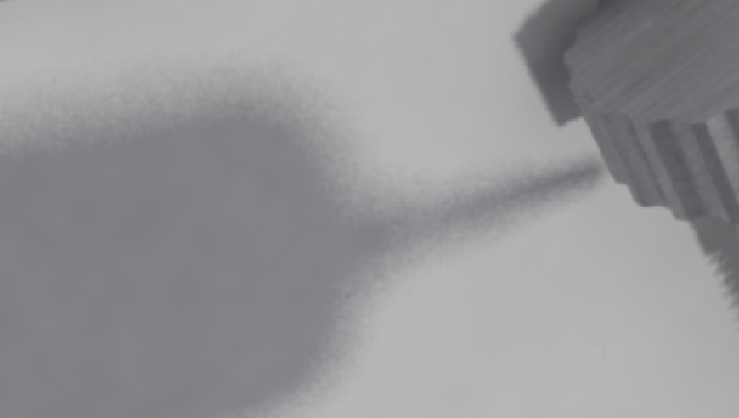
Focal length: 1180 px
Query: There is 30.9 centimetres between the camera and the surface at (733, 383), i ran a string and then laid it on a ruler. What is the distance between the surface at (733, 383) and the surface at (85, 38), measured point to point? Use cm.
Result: 19.4 centimeters
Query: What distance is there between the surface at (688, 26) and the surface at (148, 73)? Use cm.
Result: 10 centimeters
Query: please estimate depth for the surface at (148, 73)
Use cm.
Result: 21 centimeters
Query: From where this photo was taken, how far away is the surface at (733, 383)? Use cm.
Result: 30.9 centimeters
